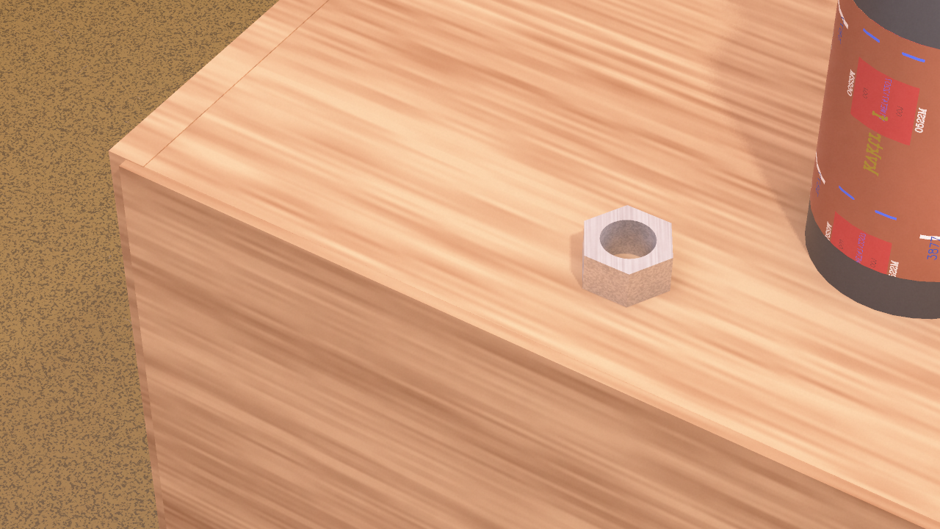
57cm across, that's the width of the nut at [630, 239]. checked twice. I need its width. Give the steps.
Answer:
57cm can't be right, so I'll go by the picture.
Depth ≈ 67.0 cm
Endpoints: (582, 256), (672, 256)
Size in the image = 672 - 582 = 90 px
Focal length ≈ 2320 px
Physical size = depth * size in the image / focal length = 67.0 * 90 / 2320 = 2.6 cm
